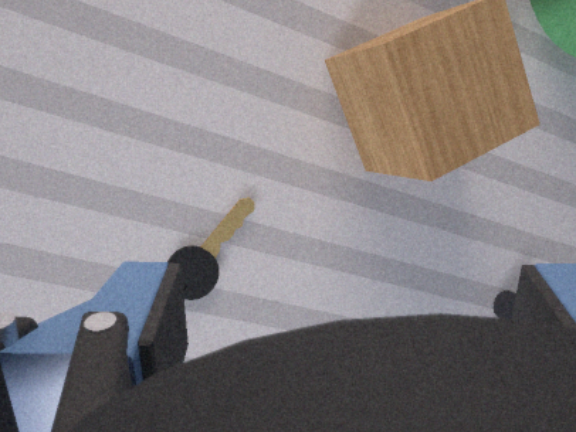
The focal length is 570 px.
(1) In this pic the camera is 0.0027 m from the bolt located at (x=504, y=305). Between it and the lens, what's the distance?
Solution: About 0.281 m, going by the photo. Is 0.0027 m a typo?
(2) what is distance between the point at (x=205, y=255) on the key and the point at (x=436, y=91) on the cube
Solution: 0.109 m
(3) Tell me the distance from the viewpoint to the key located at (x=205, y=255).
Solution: 0.231 m
